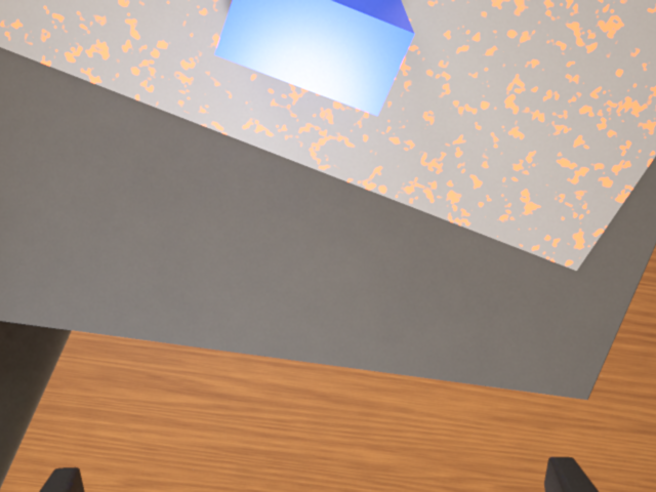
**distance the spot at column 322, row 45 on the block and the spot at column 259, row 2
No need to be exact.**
4cm

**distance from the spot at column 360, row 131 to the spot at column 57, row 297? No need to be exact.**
25cm

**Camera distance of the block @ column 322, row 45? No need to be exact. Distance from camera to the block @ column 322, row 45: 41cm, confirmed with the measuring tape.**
41cm

